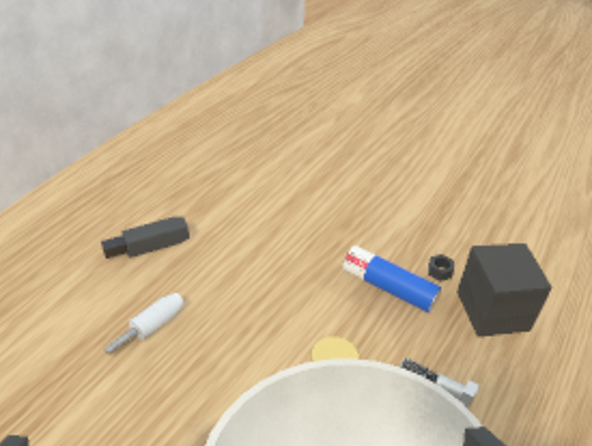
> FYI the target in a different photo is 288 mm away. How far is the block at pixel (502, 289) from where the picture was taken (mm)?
The scene depth at the block at pixel (502, 289) is 266 mm.
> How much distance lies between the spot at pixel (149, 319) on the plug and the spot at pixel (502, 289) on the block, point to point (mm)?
The straight-line distance between the spot at pixel (149, 319) on the plug and the spot at pixel (502, 289) on the block is 162 mm.
